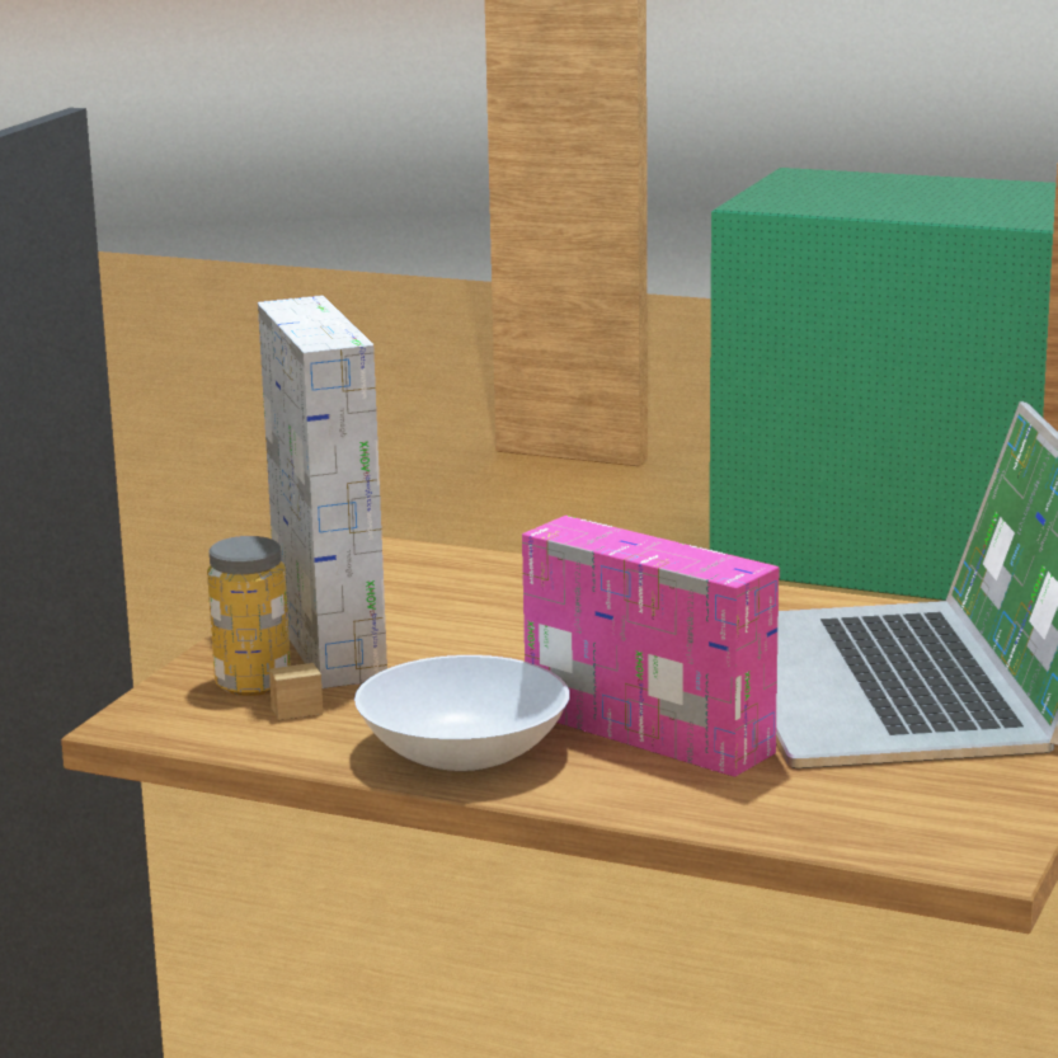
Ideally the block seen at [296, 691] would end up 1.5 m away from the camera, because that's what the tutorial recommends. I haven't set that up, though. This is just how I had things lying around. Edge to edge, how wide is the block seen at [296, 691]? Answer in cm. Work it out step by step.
Distance ≈ 221.6 cm
Edge pixels: (271, 694), (320, 688)
Size in pixels = √((320 − 271)² + (694 − 688)²) = 49 px
Focal length ≈ 2600 px
Actual size = distance × size in pixels ÷ focal length = 221.6 × 49 ÷ 2600 = 4.2 cm
